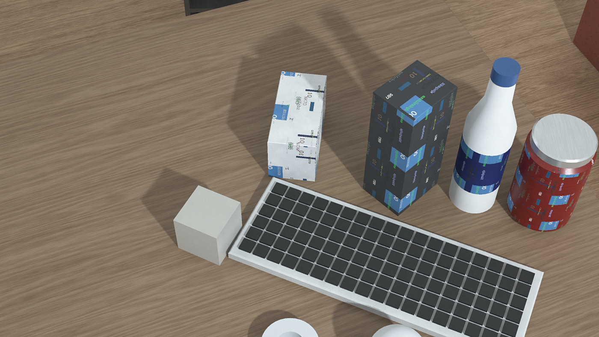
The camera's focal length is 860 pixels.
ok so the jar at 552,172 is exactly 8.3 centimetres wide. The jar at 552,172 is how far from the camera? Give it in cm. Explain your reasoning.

Physical span ≈ 8.3 cm, as given
Edges: (519, 158), (583, 186)
Span in the image = √((583 - 519)² + (186 - 158)²) = 70 px
Distance from the camera = focal length · physical span / span in the image = 860 · 8.3 / 70 = 102.0 cm
